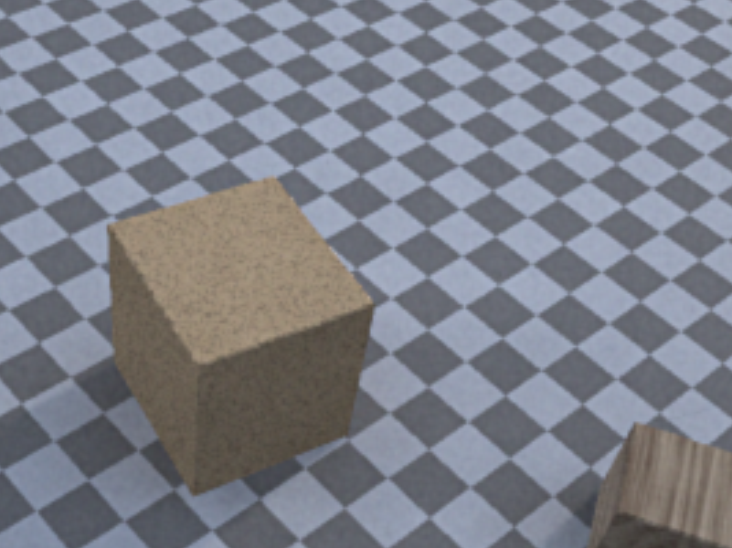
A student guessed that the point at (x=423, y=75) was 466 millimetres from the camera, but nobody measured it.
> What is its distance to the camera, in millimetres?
648 millimetres
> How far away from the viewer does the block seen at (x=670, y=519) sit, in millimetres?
399 millimetres
